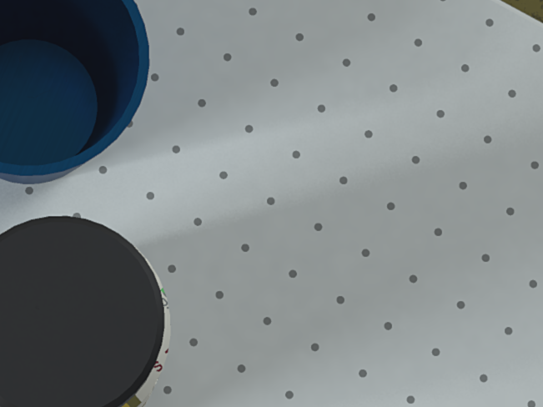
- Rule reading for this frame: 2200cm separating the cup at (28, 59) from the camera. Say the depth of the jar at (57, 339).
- 73.4cm
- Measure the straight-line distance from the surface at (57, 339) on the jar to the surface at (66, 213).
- 14.9cm
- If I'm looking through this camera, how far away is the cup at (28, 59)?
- About 88.1cm, going by the photo. Is 2200cm a typo?
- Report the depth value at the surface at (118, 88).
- 84.3cm
